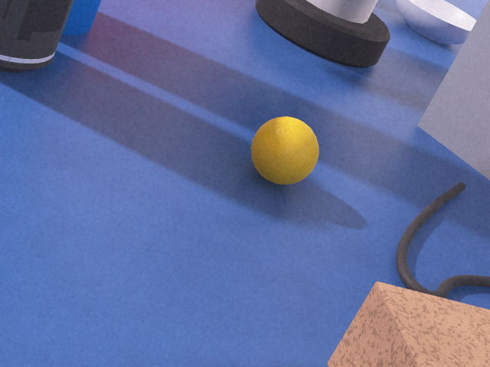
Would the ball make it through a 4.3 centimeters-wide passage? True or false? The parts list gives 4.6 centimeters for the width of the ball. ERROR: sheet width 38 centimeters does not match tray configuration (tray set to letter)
False
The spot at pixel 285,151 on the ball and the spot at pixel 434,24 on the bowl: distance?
64 centimeters
